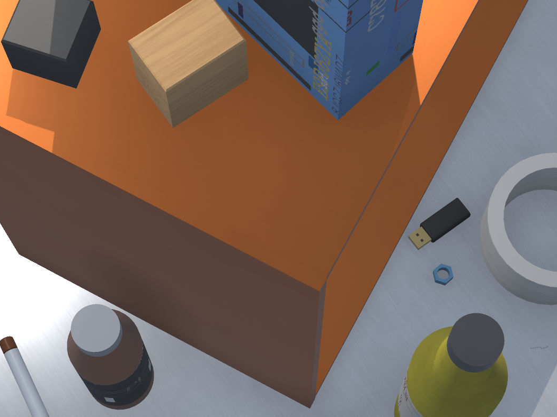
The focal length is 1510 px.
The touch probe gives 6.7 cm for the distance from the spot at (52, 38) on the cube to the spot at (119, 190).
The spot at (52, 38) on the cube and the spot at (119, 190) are 6.7 cm apart.
